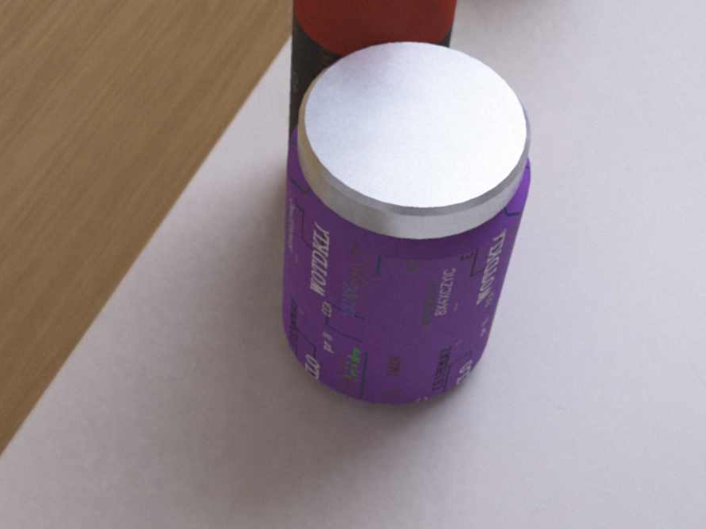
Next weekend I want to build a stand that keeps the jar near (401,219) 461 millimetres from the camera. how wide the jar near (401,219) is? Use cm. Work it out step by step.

Depth: about 42.8 cm
Edge pixels: (285, 219), (518, 227)
Apparent size = sqrt((518 - 285)^2 + (227 - 219)^2) = 233 px
Focal length: about 1300 px
Physical size = depth * apparent size / focal length = 42.8 * 233 / 1300 = 7.7 cm
